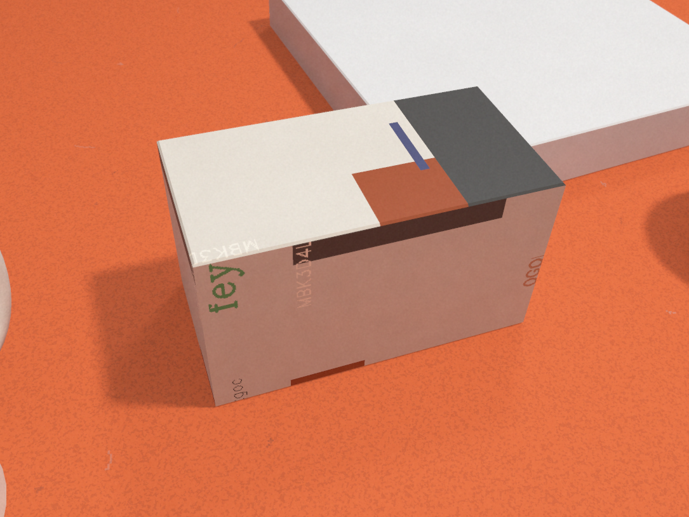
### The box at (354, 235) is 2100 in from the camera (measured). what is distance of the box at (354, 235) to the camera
Roughly 9.3 in. The 2100 in figure must have the wrong number or unit.

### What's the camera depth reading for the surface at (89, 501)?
approximately 9.7 in

